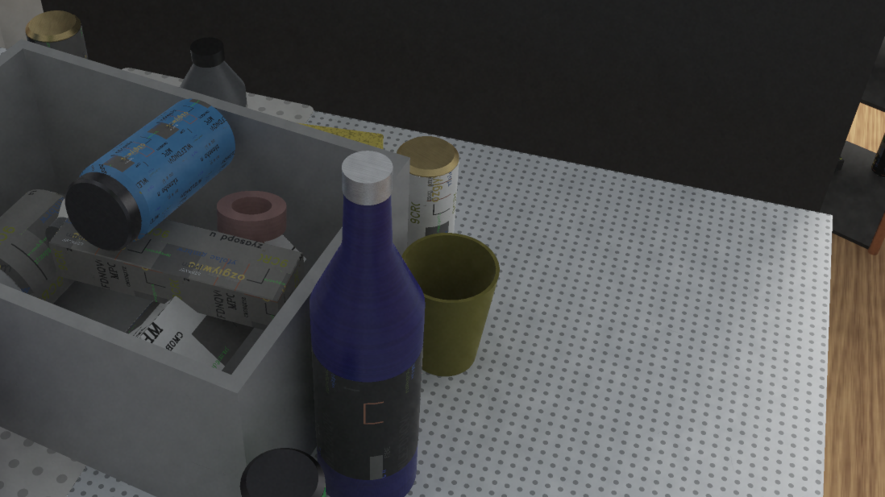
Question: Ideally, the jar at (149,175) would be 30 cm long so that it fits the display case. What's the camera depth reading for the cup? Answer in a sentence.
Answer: The cup has a depth from the camera of 92.5 cm.

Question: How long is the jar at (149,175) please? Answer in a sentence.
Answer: The span of the jar at (149,175) along its longest direction is 14.9 cm.

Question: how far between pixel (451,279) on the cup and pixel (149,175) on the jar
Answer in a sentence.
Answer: The segment joining pixel (451,279) on the cup and pixel (149,175) on the jar has a length of 26.9 cm.

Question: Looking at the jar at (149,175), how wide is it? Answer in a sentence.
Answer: In reality, the jar at (149,175) is 6.3 cm wide.

